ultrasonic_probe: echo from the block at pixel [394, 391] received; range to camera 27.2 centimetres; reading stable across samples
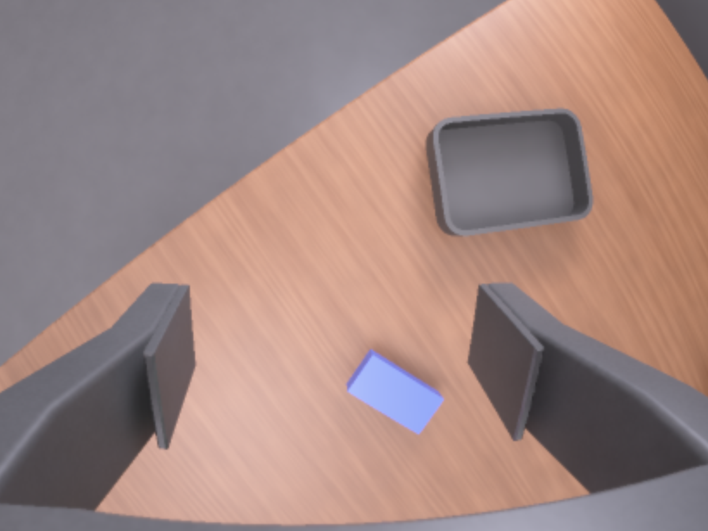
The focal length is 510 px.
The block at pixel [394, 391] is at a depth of 27.2 centimetres.
